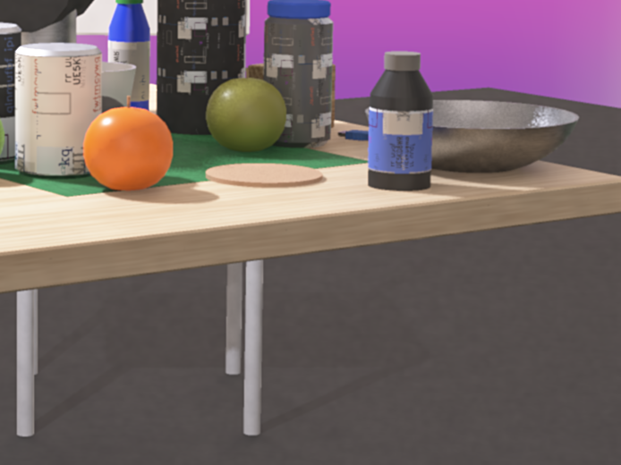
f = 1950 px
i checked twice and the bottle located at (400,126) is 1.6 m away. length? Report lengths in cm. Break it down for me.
Distance from the camera ≈ 160.0 cm (given)
Endpoints: (399, 191), (402, 52)
Size in pixels = √((402 − 399)² + (191 − 52)²) = 139 px
Physical size = distance from the camera × size in pixels ÷ focal length = 160.0 × 139 ÷ 1950 = 11.4 cm
